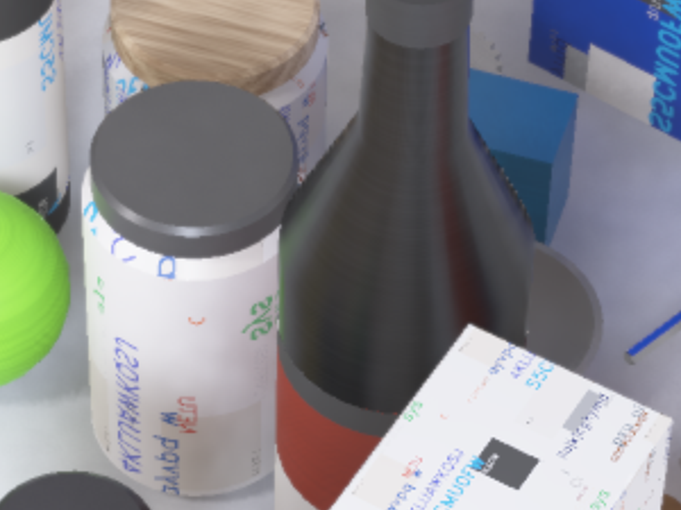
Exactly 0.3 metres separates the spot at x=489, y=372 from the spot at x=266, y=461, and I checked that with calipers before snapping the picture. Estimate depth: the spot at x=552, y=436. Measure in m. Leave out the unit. 0.824
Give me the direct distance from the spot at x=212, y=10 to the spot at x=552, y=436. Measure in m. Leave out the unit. 0.352
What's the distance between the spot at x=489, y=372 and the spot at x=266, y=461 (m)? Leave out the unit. 0.3
